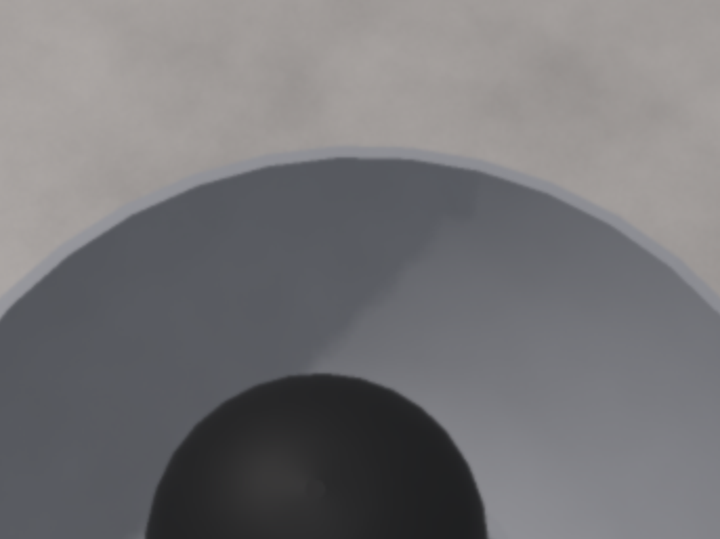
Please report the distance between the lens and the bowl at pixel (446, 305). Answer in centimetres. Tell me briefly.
Its depth is about 28 centimetres.
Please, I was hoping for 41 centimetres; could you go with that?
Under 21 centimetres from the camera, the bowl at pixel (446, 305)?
no
